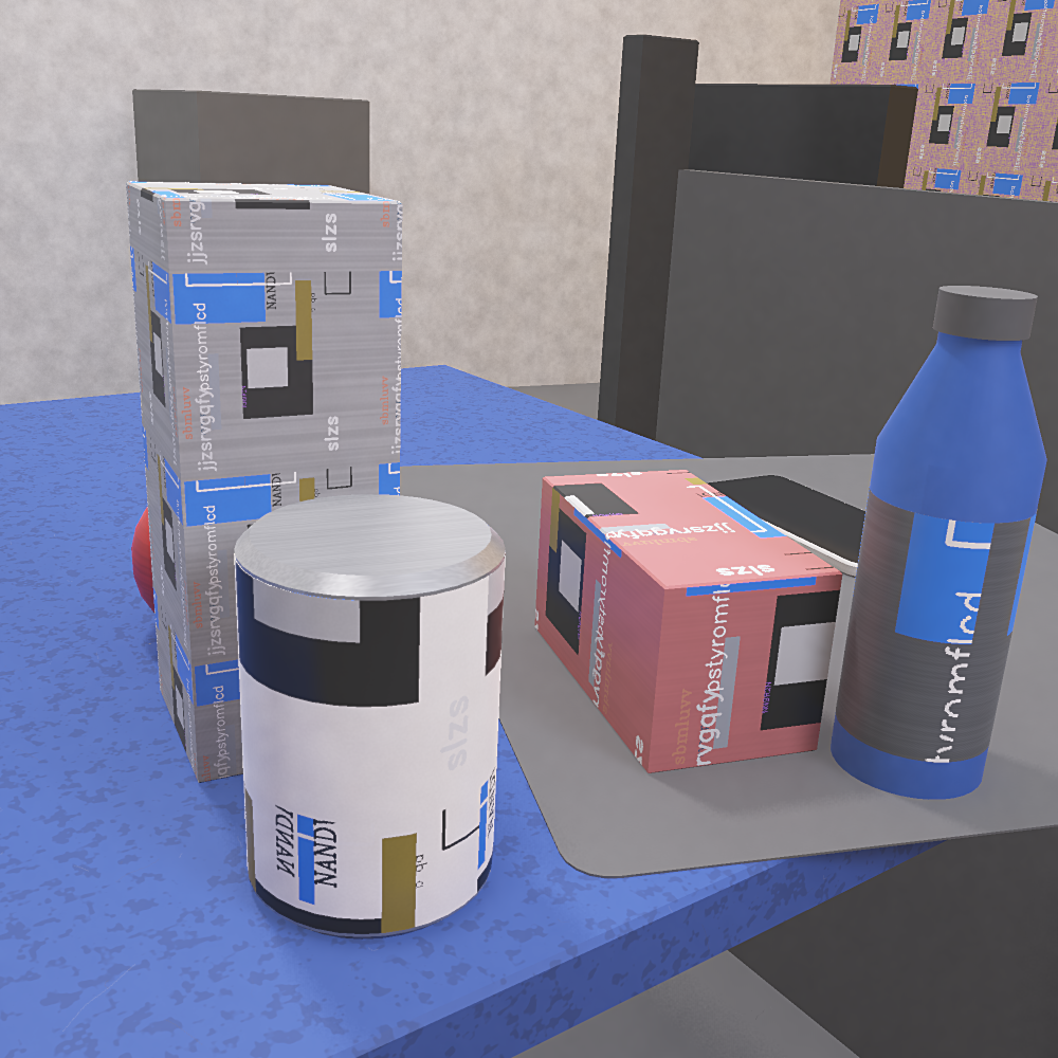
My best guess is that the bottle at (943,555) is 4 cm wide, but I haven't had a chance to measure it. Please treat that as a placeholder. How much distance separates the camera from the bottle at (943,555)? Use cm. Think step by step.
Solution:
Real span ~ 5.3 cm
Edges: (863, 524), (1026, 556)
Span in pixels = sqrt((1026 - 863)**2 + (556 - 524)**2) = 166 px
Focal length ~ 1150 px
Distance from the camera = focal length * real span / span in pixels = 1150 * 5.3 / 166 = 36.7 cm
